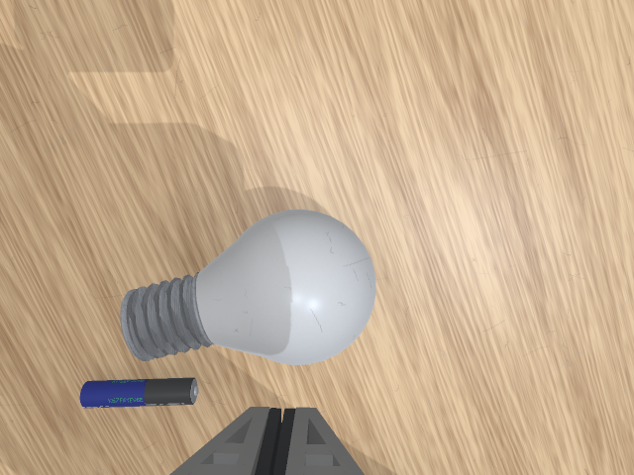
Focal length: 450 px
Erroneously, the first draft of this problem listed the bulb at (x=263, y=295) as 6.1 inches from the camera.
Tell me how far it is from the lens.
The depth is 5.1 inches.

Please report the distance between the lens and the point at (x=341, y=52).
About 6.4 inches.

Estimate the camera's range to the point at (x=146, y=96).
I'd estimate 6.5 inches.

